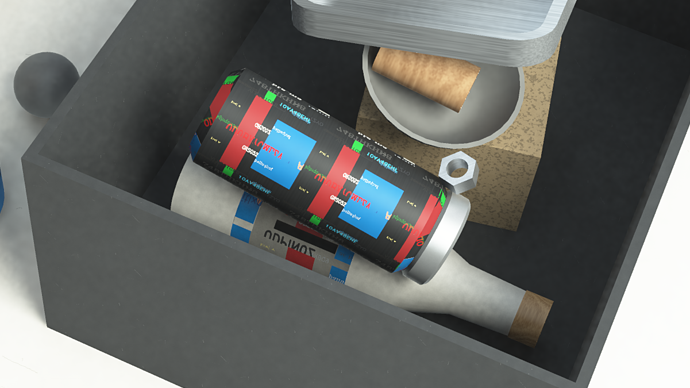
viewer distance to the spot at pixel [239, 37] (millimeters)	1000
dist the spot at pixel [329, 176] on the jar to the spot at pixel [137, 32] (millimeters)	132
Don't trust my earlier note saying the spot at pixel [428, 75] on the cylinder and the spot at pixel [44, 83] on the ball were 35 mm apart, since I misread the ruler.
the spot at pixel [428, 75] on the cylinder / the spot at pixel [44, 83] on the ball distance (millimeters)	254
